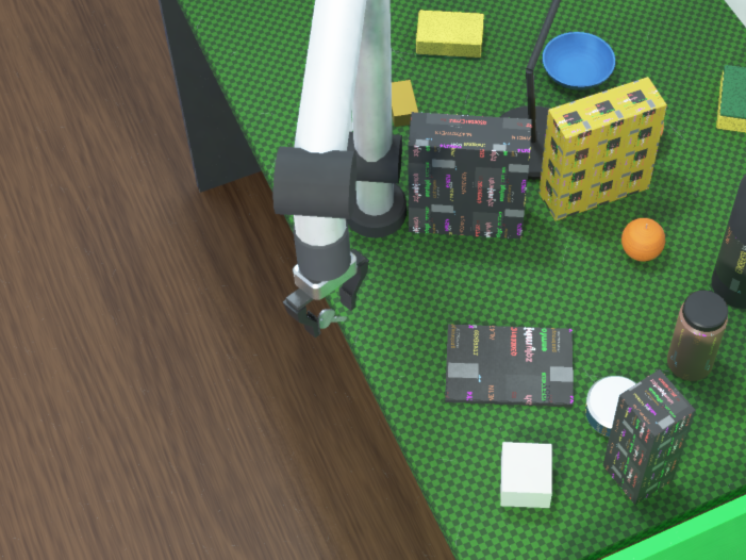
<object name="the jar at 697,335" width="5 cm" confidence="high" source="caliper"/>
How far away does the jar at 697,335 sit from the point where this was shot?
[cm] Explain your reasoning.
True span: about 5.0 cm (given)
Opposite edges: (675, 328), (719, 342)
Span in the image = sqrt((719 - 675)^2 + (342 - 328)^2) = 46 px
Focal length: about 1460 px
Distance from the camera = focal length * true span / span in the image = 1460 * 5.0 / 46 = 158.7 cm
